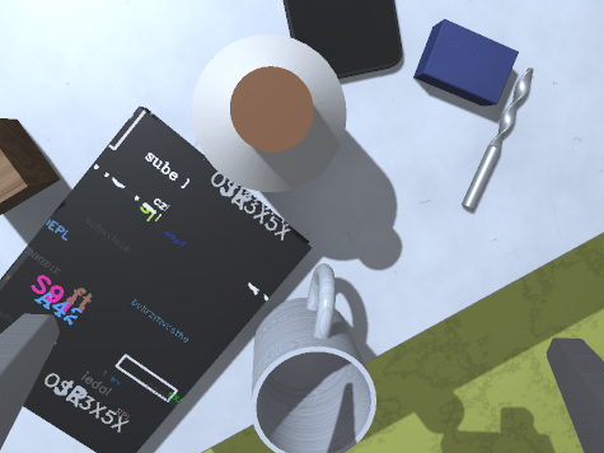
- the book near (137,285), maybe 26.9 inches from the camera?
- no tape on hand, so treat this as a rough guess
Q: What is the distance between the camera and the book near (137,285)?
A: 12.3 inches
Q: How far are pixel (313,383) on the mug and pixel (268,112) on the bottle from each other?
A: 9.4 inches
